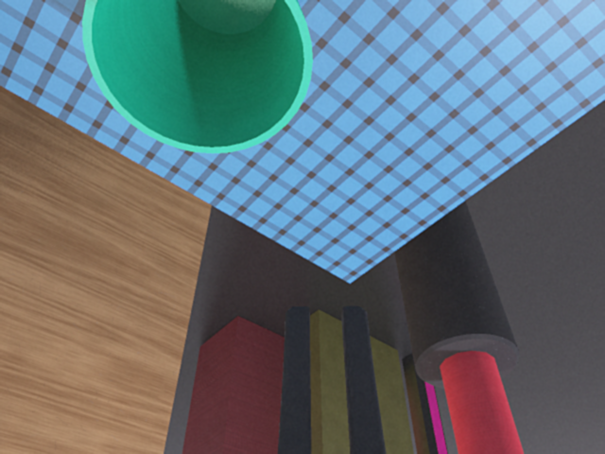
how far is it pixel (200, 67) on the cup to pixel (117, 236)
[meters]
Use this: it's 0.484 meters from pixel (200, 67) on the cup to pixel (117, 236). 0.484 meters
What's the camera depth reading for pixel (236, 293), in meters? 1.624 meters
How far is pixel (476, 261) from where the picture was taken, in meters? 0.484 meters
